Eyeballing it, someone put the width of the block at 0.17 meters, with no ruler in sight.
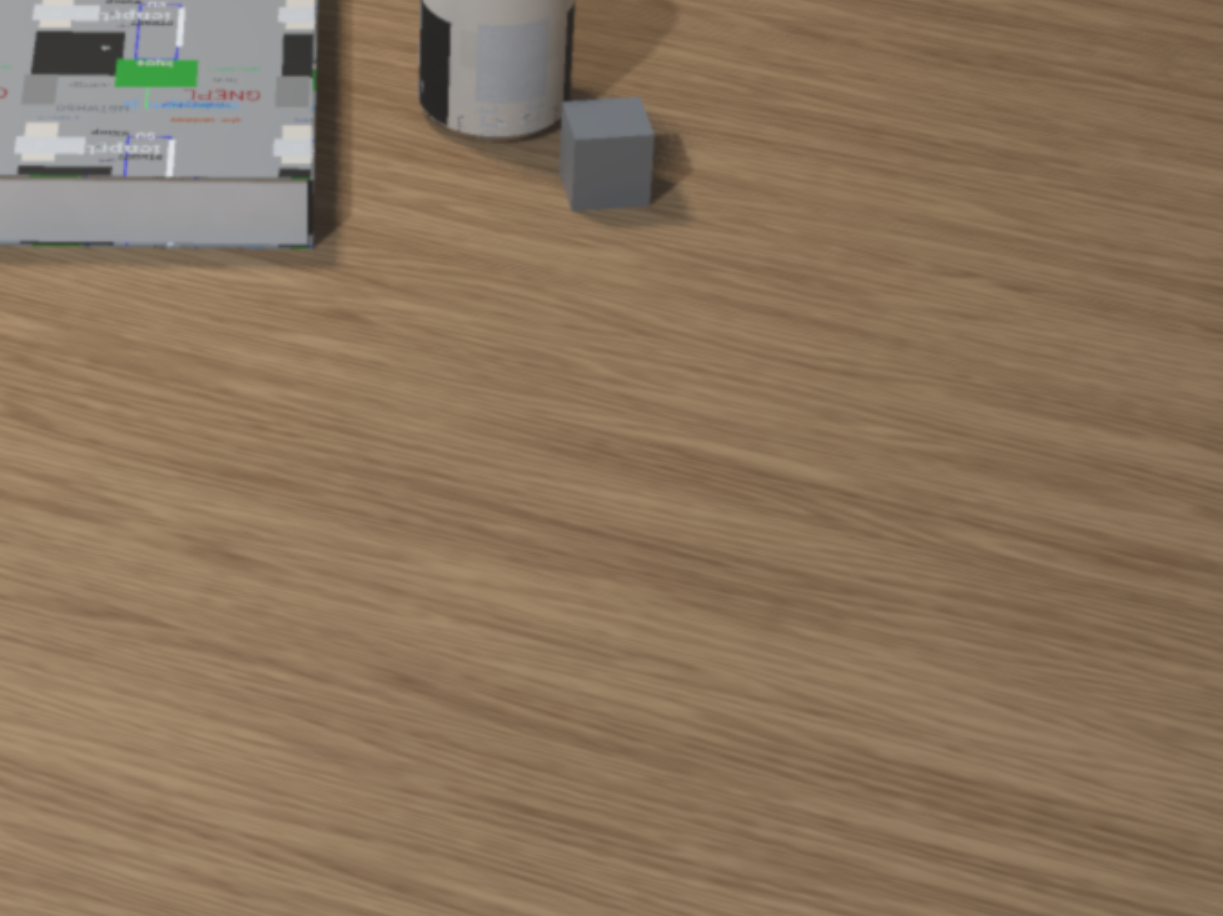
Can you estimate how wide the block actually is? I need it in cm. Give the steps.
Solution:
Depth ≈ 156.8 cm
Opposite edges: (561, 156), (651, 151)
Apparent size = √((651 − 561)² + (156 − 151)²) = 90 px
Focal length ≈ 3900 px
Physical size = depth × apparent size / focal length = 156.8 × 90 / 3900 = 3.6 cm
